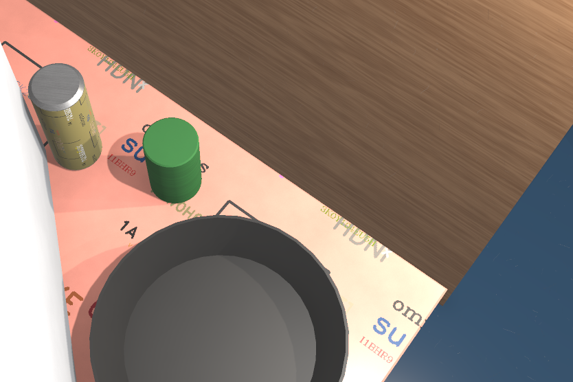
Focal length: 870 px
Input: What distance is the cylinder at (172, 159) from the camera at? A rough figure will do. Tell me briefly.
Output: The z-distance from the camera to the cylinder at (172, 159) is 84 cm.
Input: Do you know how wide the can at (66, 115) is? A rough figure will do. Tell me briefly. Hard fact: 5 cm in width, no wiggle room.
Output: The width across the can at (66, 115) works out to 5 cm.
